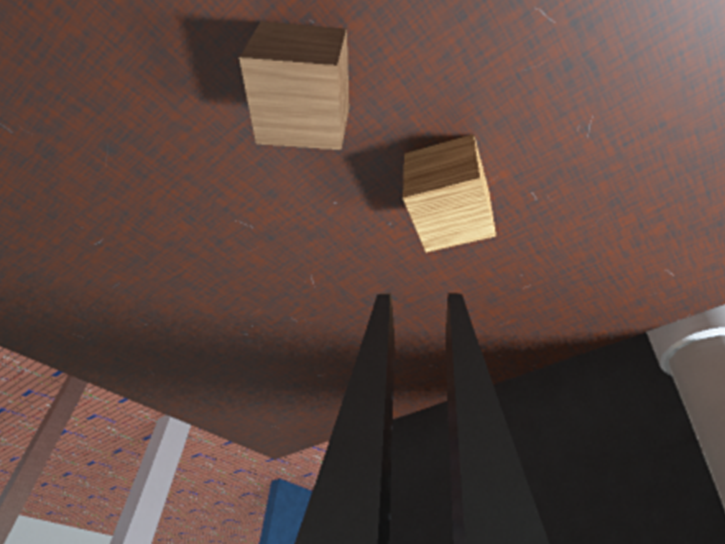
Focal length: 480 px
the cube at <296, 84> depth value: 25cm.
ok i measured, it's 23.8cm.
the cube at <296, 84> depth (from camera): 23.8cm.
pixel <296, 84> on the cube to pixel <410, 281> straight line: 20.3cm.
